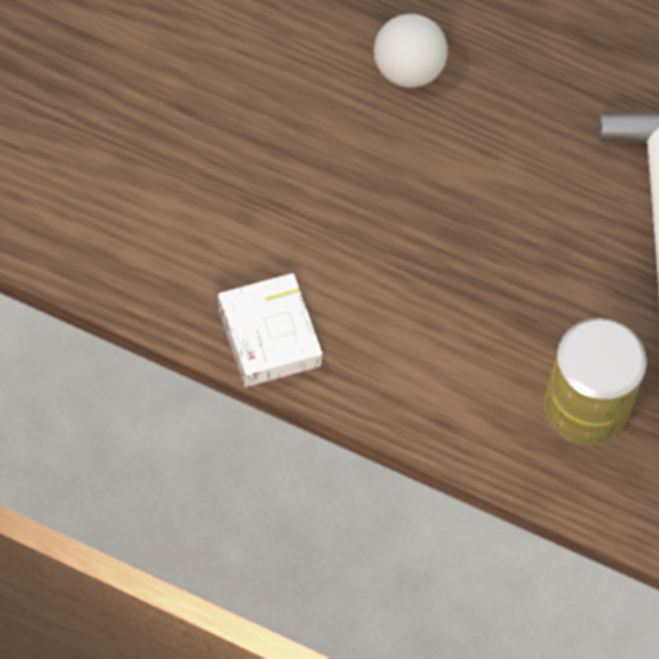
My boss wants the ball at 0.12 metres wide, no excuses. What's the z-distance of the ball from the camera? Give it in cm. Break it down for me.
Actual size ≈ 6.5 cm
Opposite edges: (375, 50), (447, 50)
Size in pixels = 447 − 375 = 72 px
Focal length ≈ 3250 px
Distance = focal length × actual size ÷ size in pixels = 3250 × 6.5 ÷ 72 = 293.4 cm
